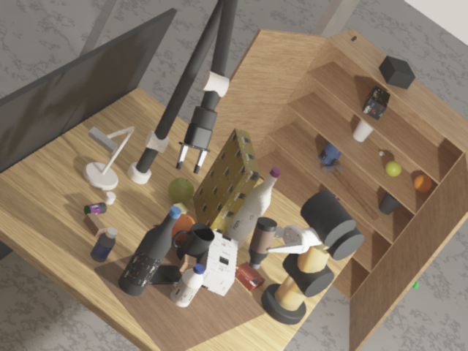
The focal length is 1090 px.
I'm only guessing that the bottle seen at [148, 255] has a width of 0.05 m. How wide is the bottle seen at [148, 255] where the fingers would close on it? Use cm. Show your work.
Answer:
Depth: about 292.8 cm
Edges: (140, 243), (163, 257)
Apparent size = sqrt((163 - 140)^2 + (257 - 243)^2) = 27 px
True size = depth * apparent size / focal length = 292.8 * 27 / 1090 = 7.3 cm
